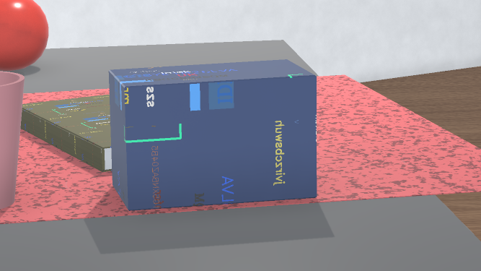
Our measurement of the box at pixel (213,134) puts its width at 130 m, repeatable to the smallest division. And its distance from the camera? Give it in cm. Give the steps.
130 m can't be right, so I'll go by the picture.
Real span ≈ 13.0 cm
Edge pixels: (111, 140), (316, 128)
Span in pixels = √((316 - 111)² + (140 - 128)²) = 205 px
Focal length ≈ 1390 px
Depth = focal length · real span / span in pixels = 1390 · 13.0 / 205 = 88.1 cm
